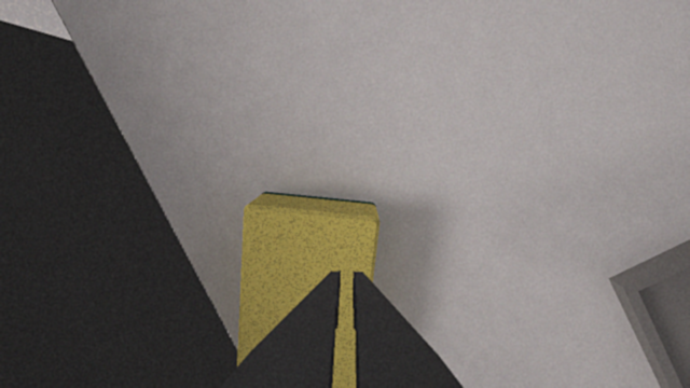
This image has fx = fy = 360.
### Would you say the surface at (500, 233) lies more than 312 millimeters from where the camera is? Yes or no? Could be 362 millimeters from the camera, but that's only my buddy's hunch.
No.

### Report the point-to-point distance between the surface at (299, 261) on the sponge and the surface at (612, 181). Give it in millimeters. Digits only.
190

